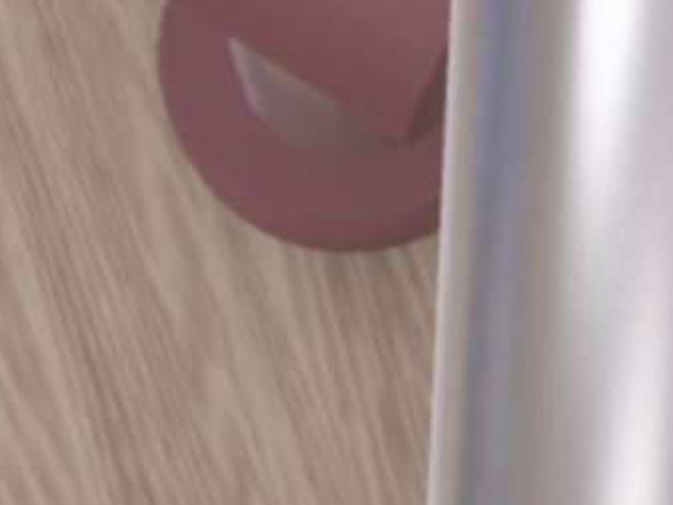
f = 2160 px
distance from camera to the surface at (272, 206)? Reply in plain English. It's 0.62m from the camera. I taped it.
It's 0.62m.
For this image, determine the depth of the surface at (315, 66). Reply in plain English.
0.463m from the camera.
